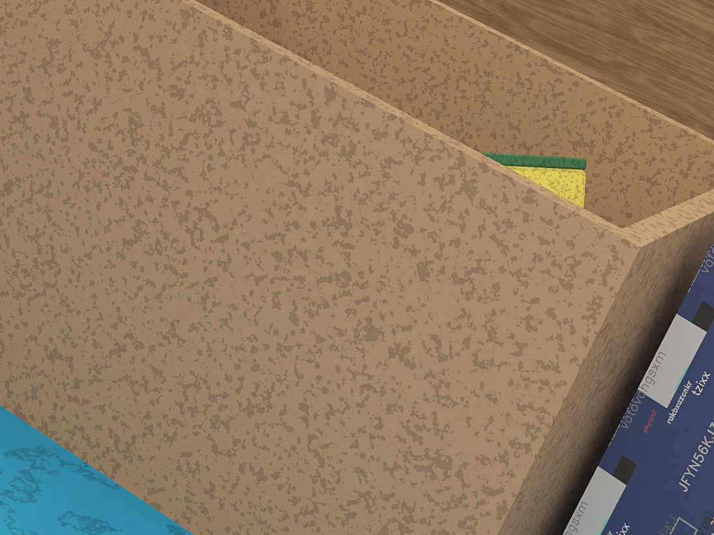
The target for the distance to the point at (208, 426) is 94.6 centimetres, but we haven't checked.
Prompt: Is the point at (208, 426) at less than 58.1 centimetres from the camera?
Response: no

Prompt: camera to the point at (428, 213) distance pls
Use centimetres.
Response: 68 centimetres from the camera.

